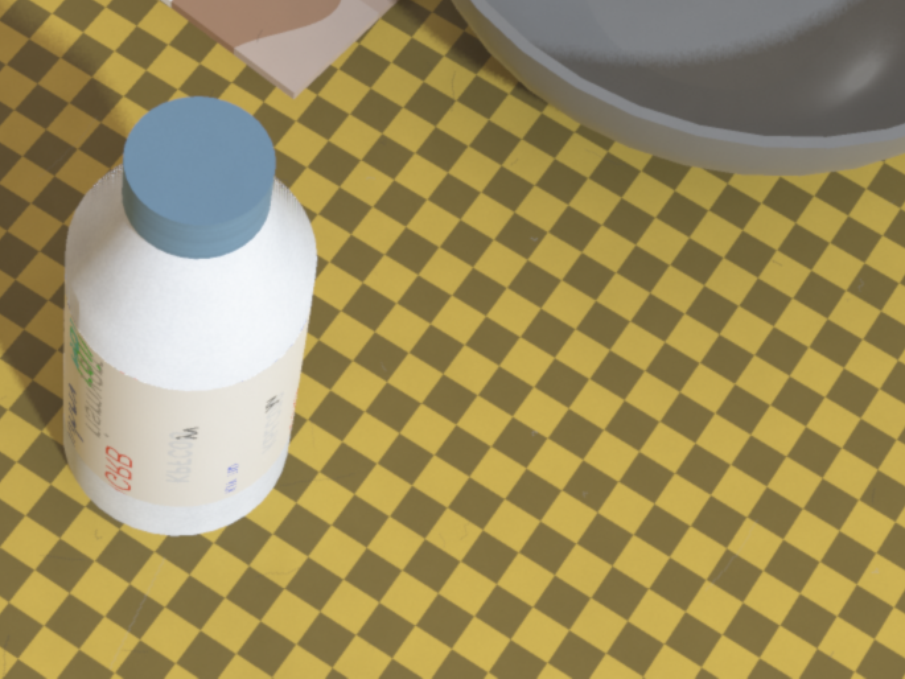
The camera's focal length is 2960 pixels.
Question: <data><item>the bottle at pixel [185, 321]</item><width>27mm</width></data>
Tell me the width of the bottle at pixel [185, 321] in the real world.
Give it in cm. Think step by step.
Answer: Actual size ≈ 2.7 cm (given)
There's nothing to calculate: the width is 2.7 cm.
